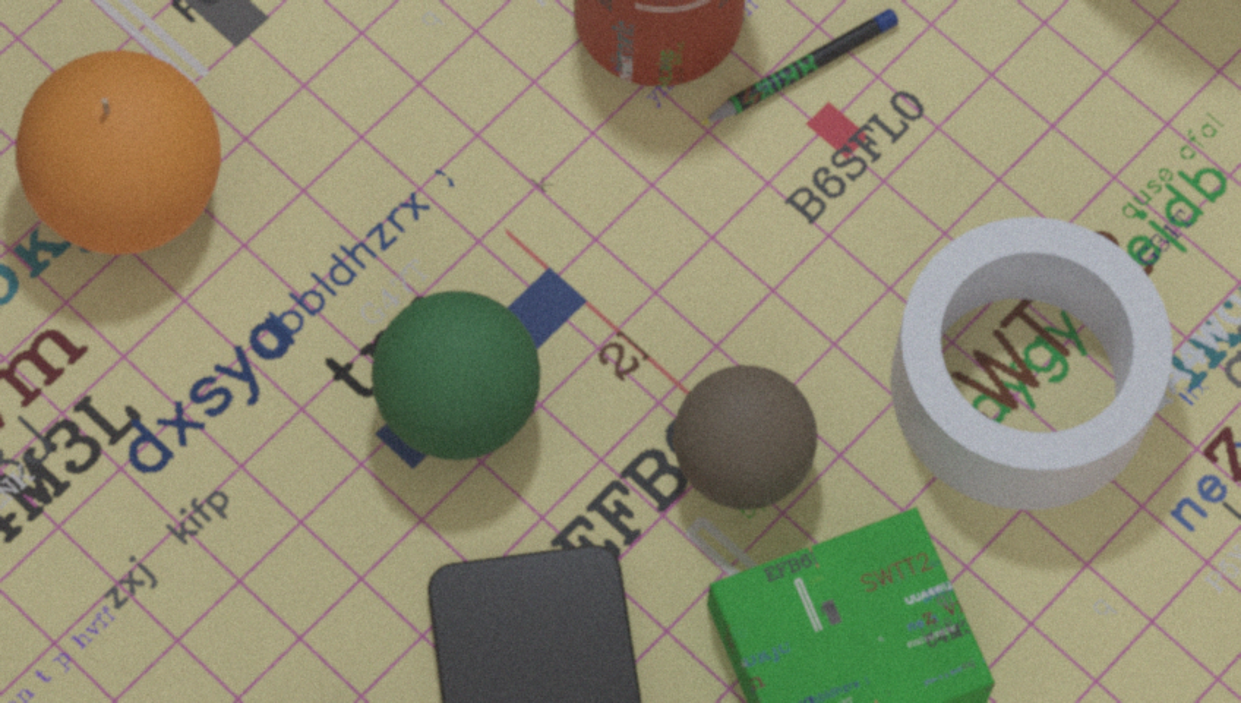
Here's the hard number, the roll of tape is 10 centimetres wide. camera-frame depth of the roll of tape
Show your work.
Physical size: about 10.0 cm (given)
Edge pixels: (900, 326), (1159, 400)
Apparent size = sqrt((1159 - 900)^2 + (400 - 326)^2) = 269 px
Focal length: about 3510 px
Depth = focal length * physical size / apparent size = 3510 * 10.0 / 269 = 130.5 cm
